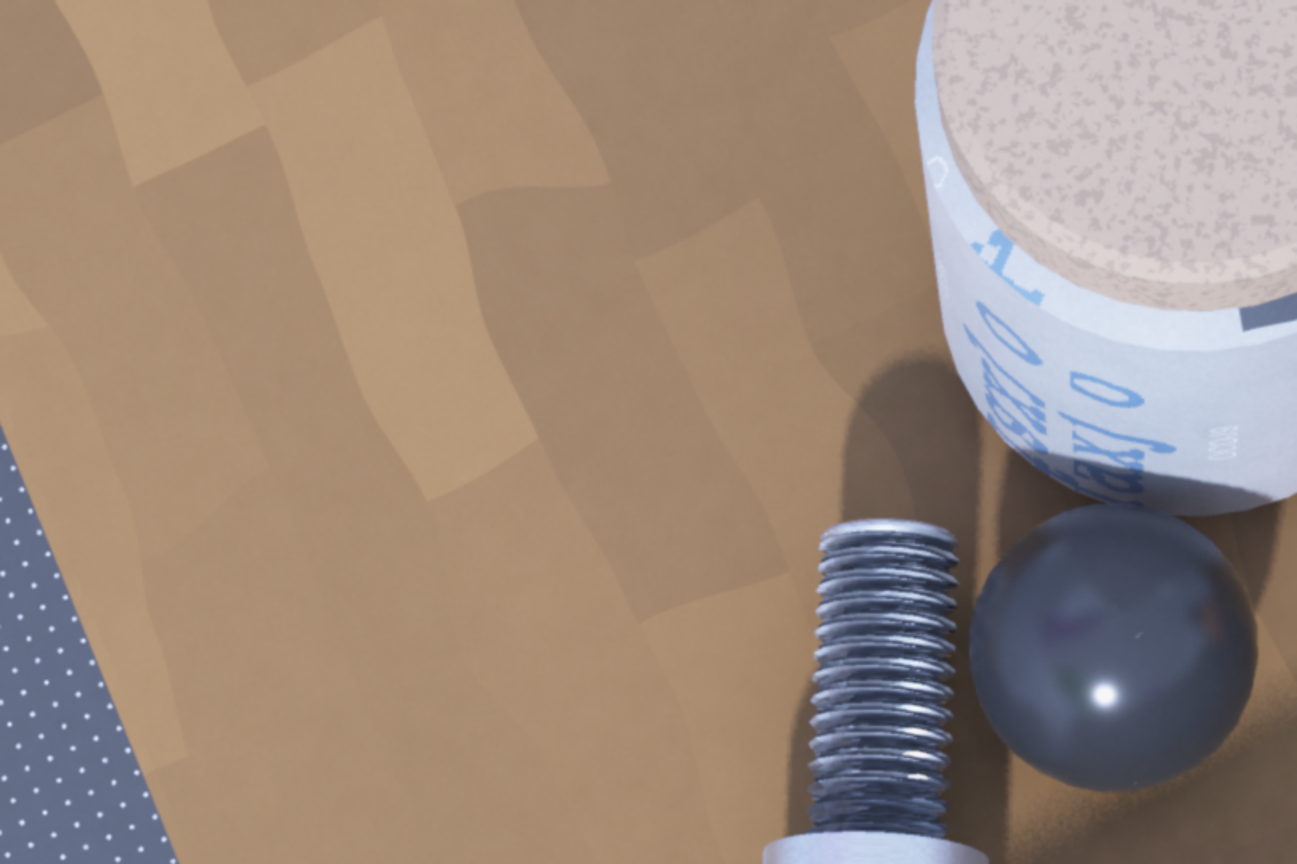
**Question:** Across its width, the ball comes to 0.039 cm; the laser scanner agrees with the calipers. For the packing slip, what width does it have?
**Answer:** That 0.039 cm doesn't fit this picture. I'd estimate 0.039 meters.

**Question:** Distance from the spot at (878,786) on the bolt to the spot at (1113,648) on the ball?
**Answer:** approx 0.039 meters

